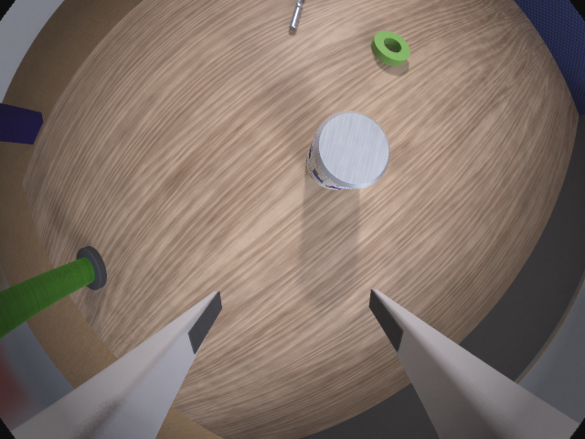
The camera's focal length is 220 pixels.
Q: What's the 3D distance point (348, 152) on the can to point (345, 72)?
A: 18.8 cm.
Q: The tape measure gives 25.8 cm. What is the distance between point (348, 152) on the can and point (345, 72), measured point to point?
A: 25.8 cm.
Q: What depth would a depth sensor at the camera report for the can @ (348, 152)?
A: 25.2 cm.
